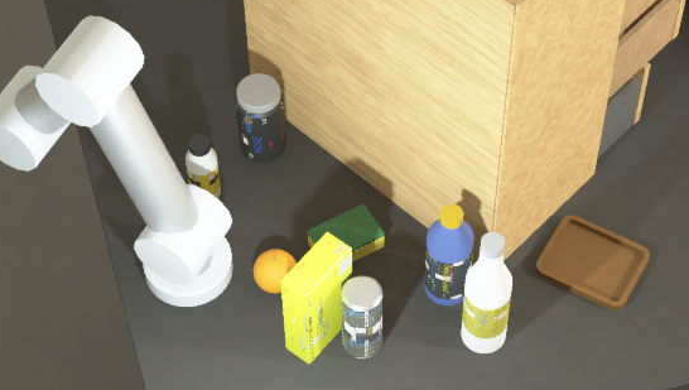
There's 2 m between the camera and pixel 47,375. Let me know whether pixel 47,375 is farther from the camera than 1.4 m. Yes
